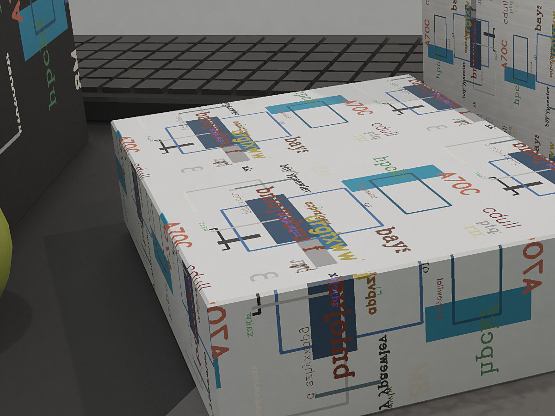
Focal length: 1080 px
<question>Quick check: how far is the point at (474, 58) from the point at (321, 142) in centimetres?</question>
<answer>I'd say 11.6 cm.</answer>
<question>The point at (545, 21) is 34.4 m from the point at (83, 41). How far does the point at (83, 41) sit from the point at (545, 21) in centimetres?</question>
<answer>It looks closer to 34.4 cm, so I'd double-check that 34.4 m.</answer>
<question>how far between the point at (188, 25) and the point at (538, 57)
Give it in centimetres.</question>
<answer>That's roughly 56 cm.</answer>
